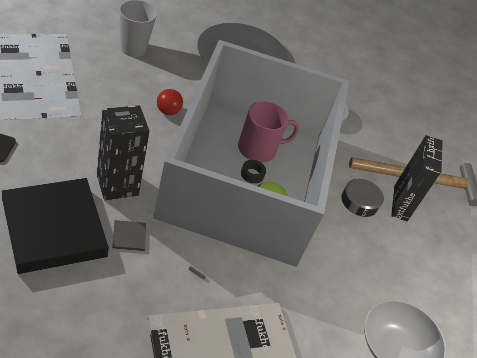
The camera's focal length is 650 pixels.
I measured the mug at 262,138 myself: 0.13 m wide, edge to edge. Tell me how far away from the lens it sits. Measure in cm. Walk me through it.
Actual size = 13.0 cm (your figure)
Endpoints: (241, 152), (284, 110)
Size in pixels = √((284 - 241)² + (152 - 110)²) = 60 px
Distance from the camera = focal length × actual size / size in pixels = 650 × 13.0 / 60 = 140.8 cm
